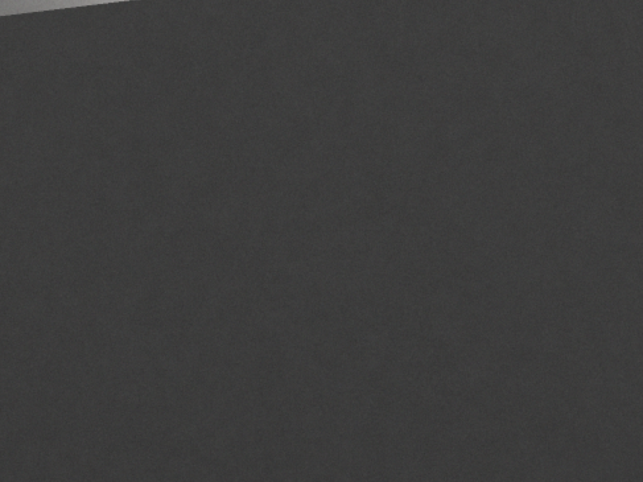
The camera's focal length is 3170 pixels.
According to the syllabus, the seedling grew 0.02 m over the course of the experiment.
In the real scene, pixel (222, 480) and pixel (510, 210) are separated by 0.29 m, point to point.
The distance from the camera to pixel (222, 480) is 2.13 m.
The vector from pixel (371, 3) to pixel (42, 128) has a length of 0.21 m.
